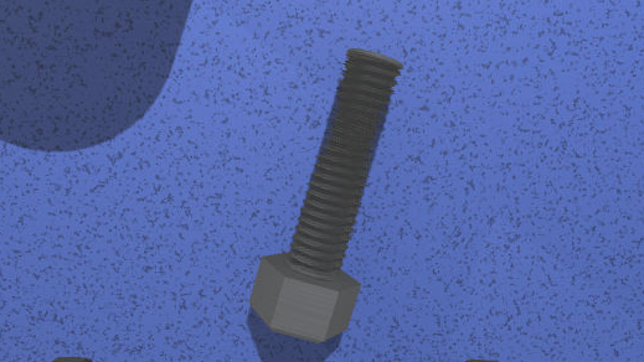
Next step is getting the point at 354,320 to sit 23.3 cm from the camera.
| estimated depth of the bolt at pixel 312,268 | 17.5 cm |
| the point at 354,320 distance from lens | 20.1 cm |
